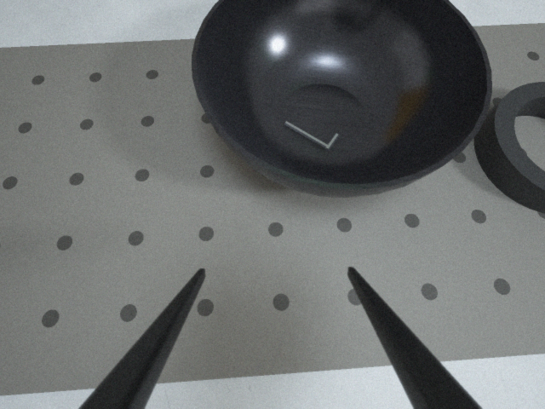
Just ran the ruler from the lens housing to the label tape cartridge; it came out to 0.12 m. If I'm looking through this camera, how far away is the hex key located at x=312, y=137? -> In camera coordinates, the hex key located at x=312, y=137 has a depth of 0.233 m.
